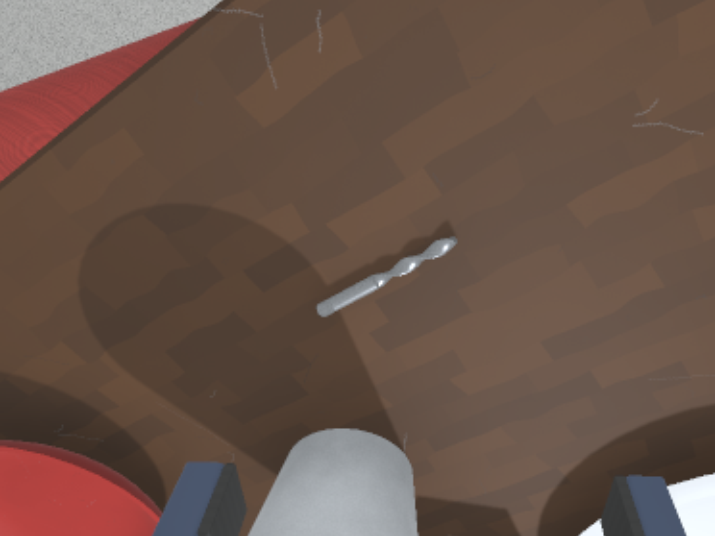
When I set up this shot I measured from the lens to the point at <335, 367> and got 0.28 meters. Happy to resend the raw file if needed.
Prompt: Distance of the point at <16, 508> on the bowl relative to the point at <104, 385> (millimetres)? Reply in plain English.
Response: I get 136 millimeters.

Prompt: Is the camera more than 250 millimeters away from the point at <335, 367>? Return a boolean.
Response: True

